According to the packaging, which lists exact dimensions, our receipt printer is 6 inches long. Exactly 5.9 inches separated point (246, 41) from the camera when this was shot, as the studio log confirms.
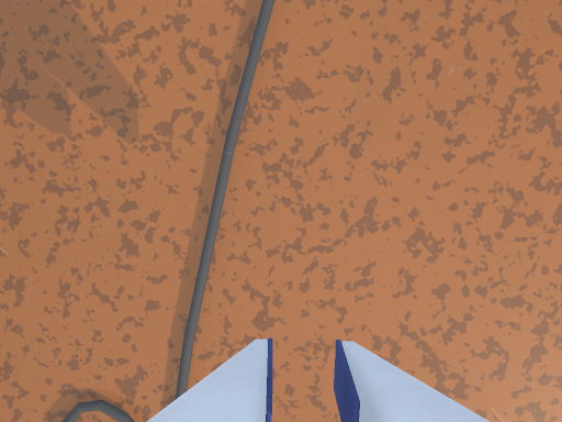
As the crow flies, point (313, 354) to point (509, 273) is 2.8 inches.
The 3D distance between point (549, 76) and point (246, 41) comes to 3.7 inches.
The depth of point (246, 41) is 5.9 inches.
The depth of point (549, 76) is 5.8 inches.
